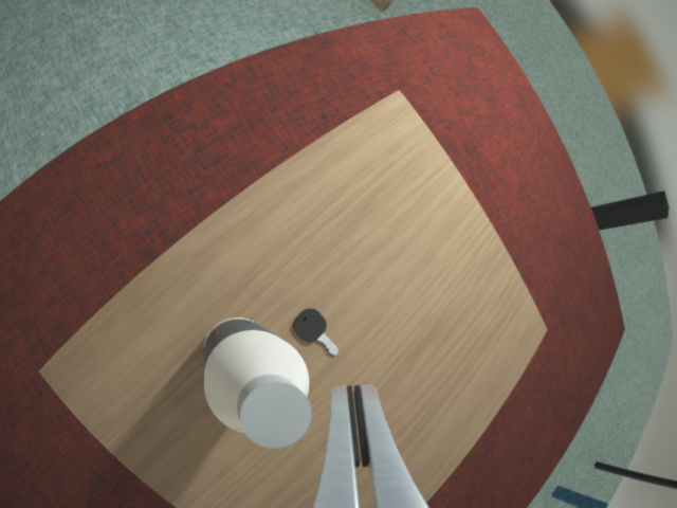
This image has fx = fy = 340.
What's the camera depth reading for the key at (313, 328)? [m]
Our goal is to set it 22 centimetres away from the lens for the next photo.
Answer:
About 0.288 m.
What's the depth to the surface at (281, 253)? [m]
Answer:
The depth is 0.288 m.
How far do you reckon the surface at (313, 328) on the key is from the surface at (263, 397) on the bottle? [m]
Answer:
About 0.165 m.
